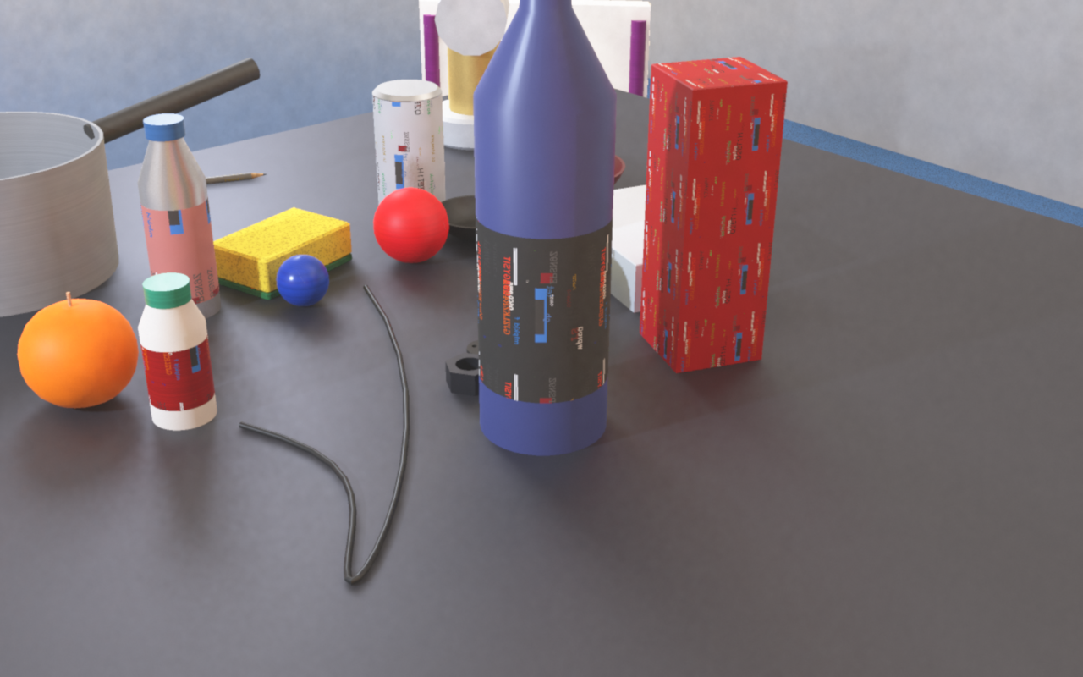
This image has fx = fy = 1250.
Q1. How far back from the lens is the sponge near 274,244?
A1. around 106.3 cm

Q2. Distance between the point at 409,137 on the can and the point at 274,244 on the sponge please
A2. around 18.8 cm

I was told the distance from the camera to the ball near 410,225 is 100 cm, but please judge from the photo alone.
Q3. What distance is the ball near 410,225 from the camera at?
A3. around 107.9 cm

